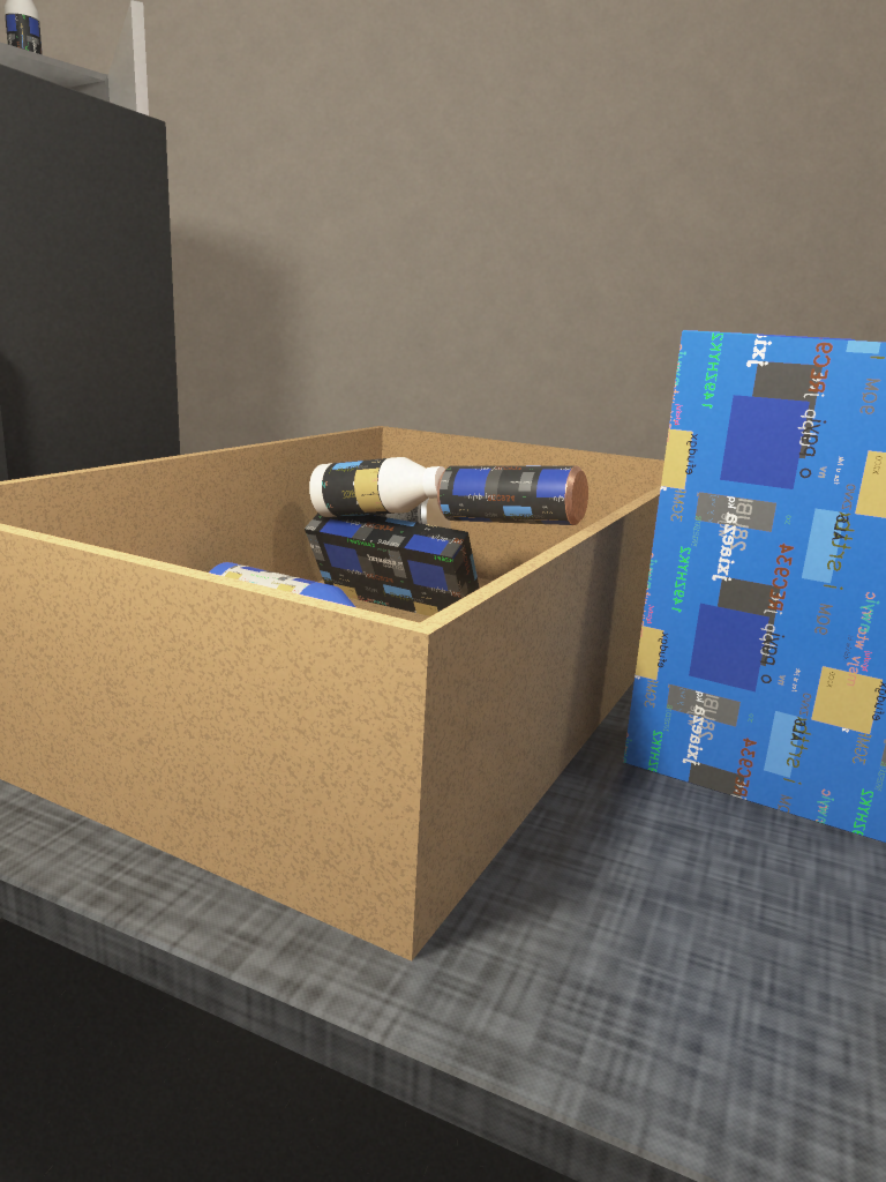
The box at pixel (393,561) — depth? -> 82.8 centimeters
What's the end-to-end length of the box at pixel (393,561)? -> 17.9 centimeters
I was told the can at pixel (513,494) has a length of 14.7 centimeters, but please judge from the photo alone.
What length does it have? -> 13.9 centimeters
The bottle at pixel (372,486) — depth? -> 79.5 centimeters
